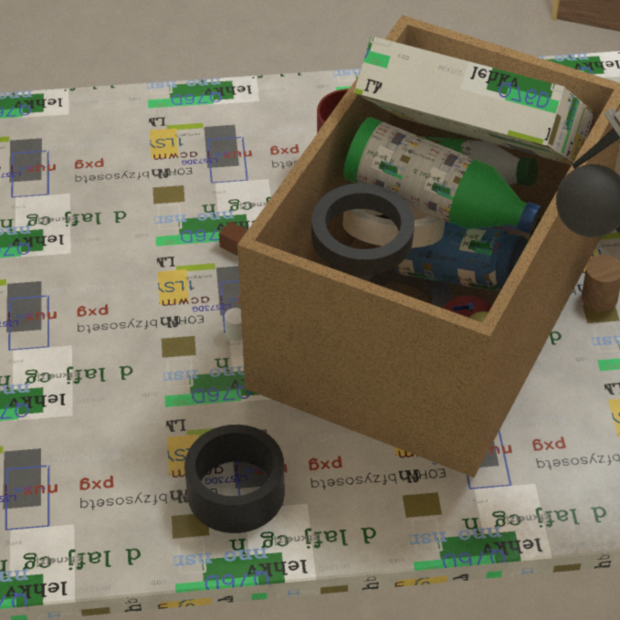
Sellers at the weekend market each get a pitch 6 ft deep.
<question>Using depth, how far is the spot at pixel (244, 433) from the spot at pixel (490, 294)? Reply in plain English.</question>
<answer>Somewhere around 1.1 ft.</answer>
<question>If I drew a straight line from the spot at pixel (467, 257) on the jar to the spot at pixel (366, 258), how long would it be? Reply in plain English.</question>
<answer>Just about 0.5 ft.</answer>
